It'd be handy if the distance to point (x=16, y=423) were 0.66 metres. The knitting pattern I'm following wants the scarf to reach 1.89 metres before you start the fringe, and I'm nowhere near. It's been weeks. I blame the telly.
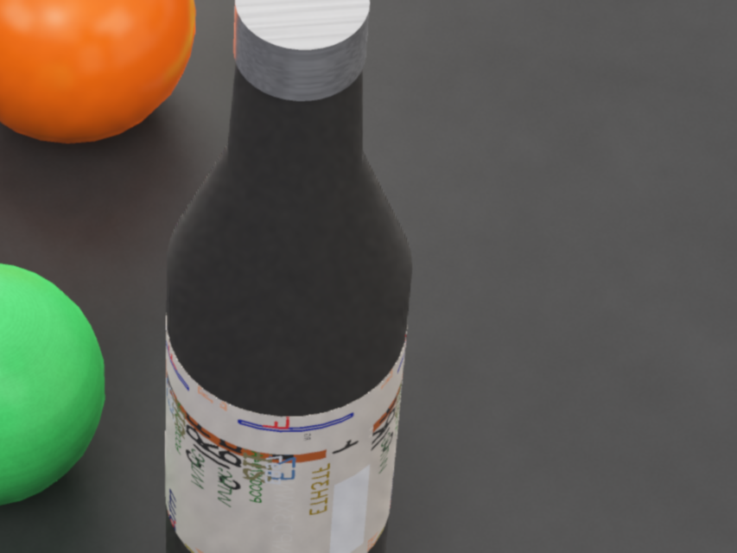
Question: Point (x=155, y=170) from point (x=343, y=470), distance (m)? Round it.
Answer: About 0.2 metres.

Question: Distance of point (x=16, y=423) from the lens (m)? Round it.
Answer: Roughly 0.9 metres from the viewpoint.

